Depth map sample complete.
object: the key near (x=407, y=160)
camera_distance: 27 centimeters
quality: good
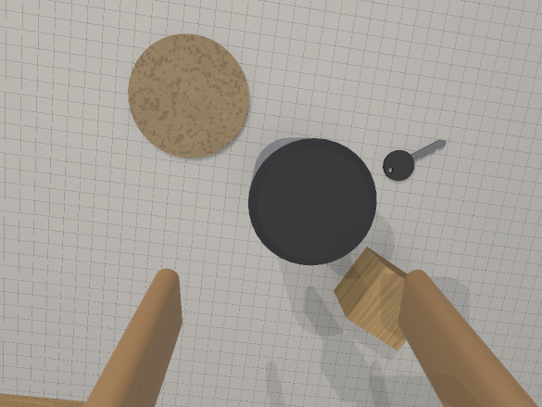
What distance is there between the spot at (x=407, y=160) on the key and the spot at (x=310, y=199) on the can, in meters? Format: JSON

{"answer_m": 0.16}

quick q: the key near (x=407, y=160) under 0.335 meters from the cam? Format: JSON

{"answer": true}

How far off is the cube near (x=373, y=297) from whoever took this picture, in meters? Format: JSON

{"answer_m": 0.244}

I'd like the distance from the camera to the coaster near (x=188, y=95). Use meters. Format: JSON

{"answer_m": 0.257}

